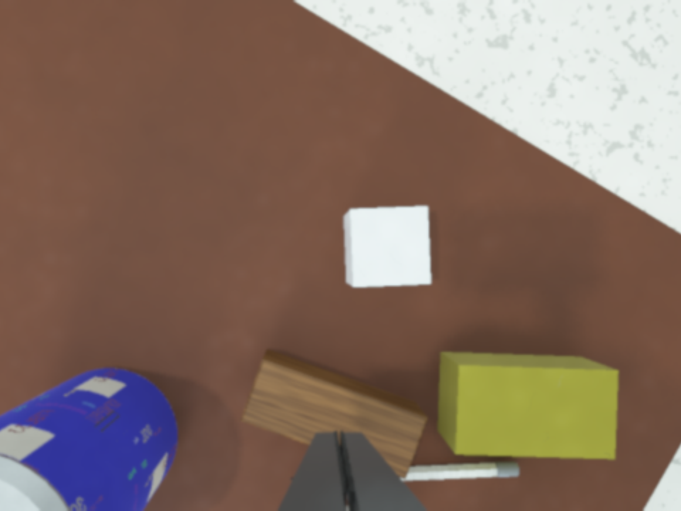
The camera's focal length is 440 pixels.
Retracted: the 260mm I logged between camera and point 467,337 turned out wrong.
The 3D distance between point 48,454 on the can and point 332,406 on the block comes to 121mm.
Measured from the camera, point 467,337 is 253mm away.
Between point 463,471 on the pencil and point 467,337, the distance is 73mm.
